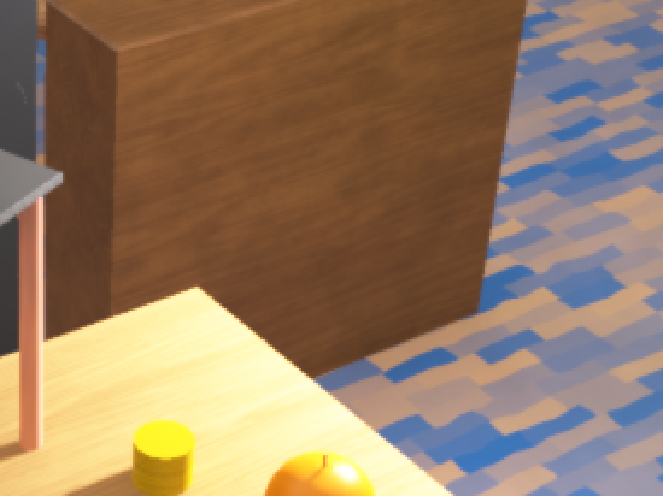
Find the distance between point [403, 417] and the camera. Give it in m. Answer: 2.65
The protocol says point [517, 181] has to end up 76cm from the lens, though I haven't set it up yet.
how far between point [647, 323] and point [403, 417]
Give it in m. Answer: 0.43
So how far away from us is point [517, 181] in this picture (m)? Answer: 3.19
